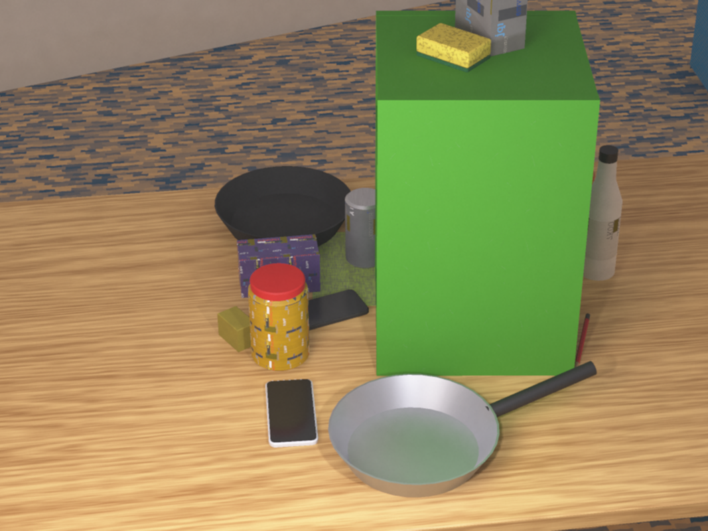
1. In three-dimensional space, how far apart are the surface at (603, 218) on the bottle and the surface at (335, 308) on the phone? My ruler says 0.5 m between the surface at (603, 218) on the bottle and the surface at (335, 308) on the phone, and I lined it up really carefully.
Using the given value, 0.5 m.
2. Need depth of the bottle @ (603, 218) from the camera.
2.69 m from the camera.
